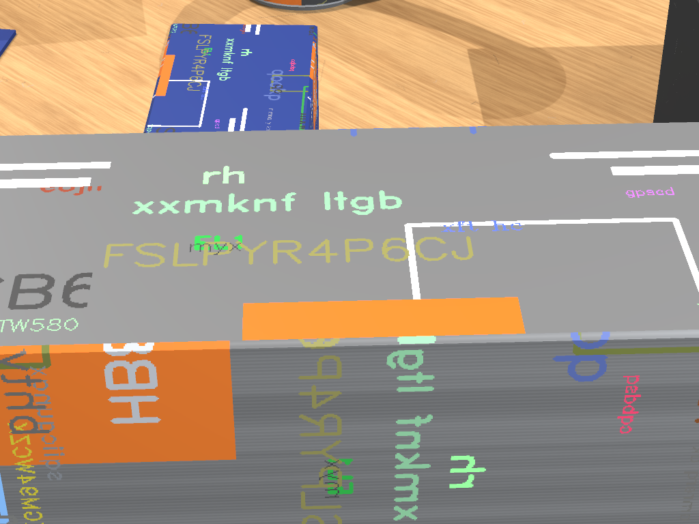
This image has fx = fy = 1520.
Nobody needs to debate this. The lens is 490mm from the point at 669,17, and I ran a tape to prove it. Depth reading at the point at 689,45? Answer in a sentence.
The range from the camera to the point at 689,45 is 467mm.
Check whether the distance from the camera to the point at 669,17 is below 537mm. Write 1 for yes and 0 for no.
1
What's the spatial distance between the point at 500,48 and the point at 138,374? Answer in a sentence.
The Euclidean distance from the point at 500,48 to the point at 138,374 measures 452mm.
